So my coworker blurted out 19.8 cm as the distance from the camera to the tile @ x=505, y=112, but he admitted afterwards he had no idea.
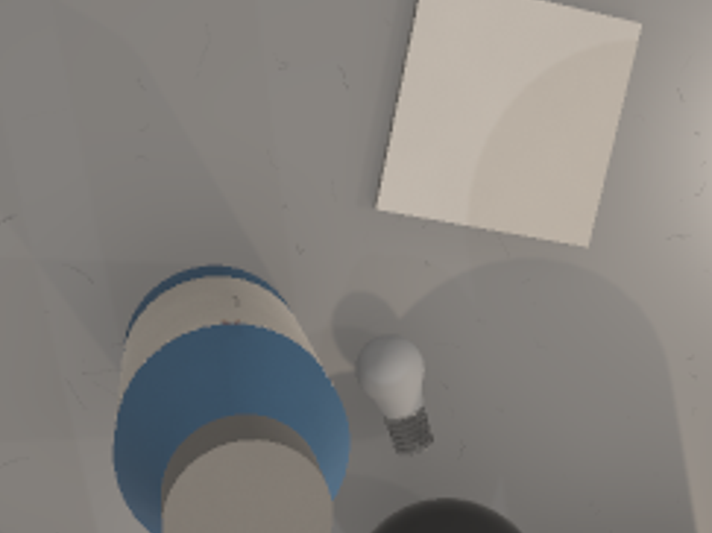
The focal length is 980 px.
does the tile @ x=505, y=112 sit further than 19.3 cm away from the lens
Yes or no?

Yes.

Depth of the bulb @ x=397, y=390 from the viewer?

The bulb @ x=397, y=390 sits 26.6 cm from the camera.

